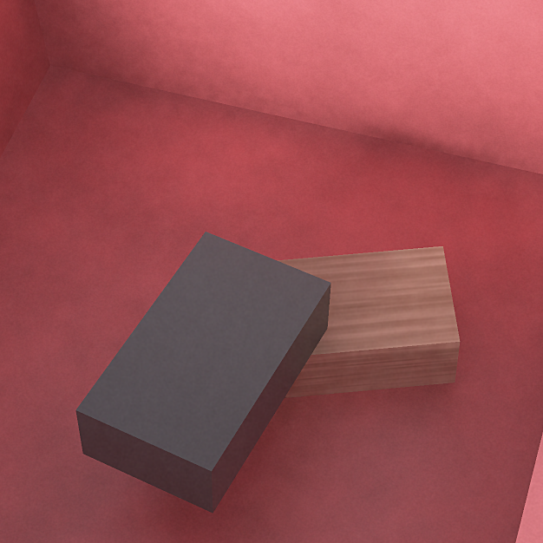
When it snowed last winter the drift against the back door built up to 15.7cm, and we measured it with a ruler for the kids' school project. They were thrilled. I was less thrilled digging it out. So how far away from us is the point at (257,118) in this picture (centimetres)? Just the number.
70.7
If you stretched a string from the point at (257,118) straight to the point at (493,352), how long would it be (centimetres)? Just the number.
17.3
